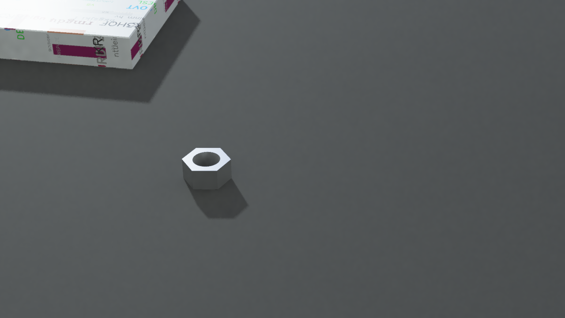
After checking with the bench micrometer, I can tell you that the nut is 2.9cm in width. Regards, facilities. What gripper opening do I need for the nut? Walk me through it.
Real size ≈ 2.9 cm, as given
So the width is 2.9 cm.
